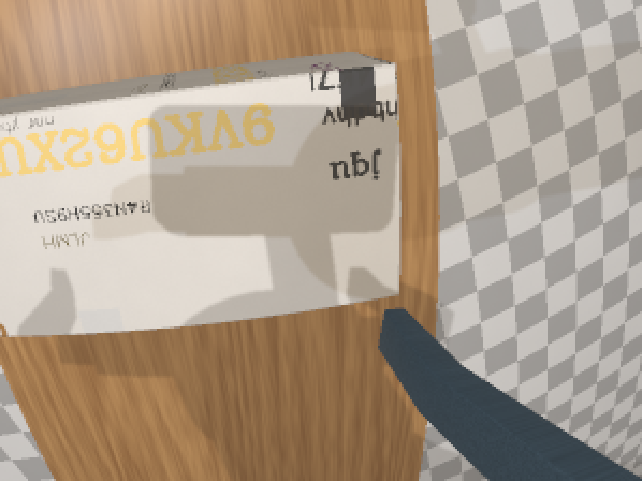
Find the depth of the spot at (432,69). Estimated at 0.2 m.
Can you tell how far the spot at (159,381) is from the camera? The camera is 0.235 m from the spot at (159,381).
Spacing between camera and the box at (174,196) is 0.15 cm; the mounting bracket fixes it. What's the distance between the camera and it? About 0.148 m, going by the photo. Is 0.15 cm a typo?
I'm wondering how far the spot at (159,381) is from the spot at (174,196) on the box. The distance is about 0.123 m.
